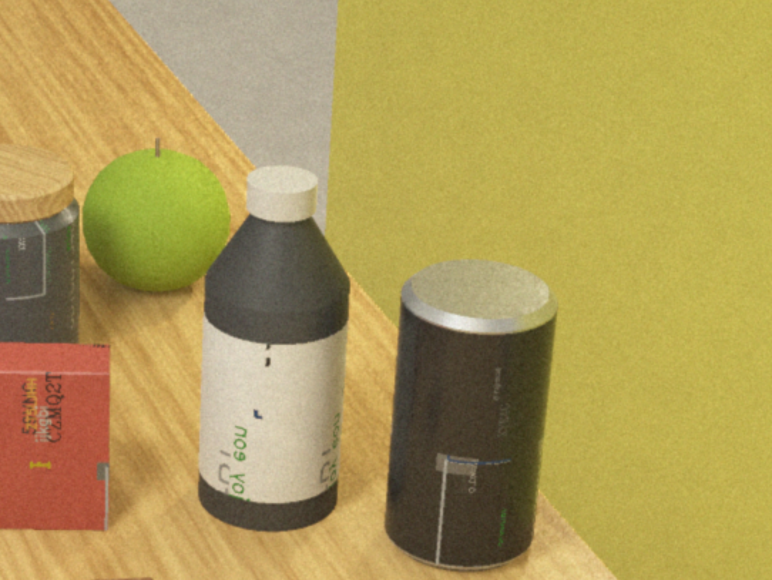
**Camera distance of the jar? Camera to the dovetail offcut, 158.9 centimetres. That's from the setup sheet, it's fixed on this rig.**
Close to 112.3 centimetres.

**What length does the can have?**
Estimated 13.3 centimetres.

